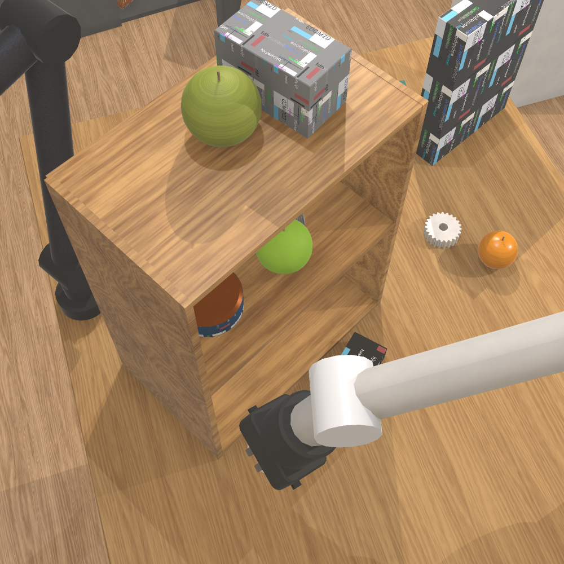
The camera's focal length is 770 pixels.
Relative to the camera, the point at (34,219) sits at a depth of 2179 millimeters.
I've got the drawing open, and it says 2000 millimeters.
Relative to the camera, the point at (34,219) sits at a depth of 2000 millimeters.
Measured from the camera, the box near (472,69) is 1052 millimeters away.
